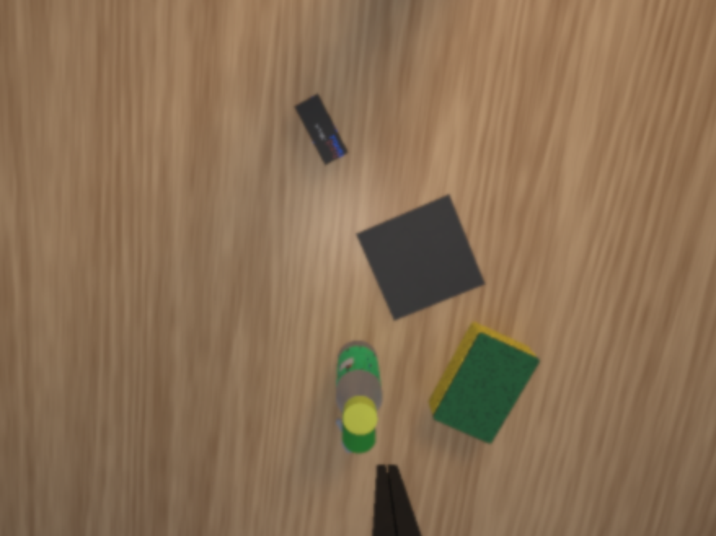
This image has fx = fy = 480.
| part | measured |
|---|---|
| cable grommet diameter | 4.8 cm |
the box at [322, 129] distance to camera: 45.5 cm
